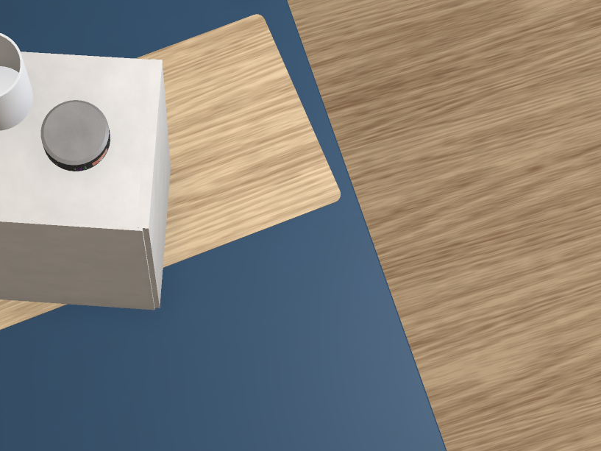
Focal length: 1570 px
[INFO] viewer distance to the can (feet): 6.4
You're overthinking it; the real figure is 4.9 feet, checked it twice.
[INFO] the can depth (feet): 4.9
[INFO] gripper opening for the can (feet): 0.2
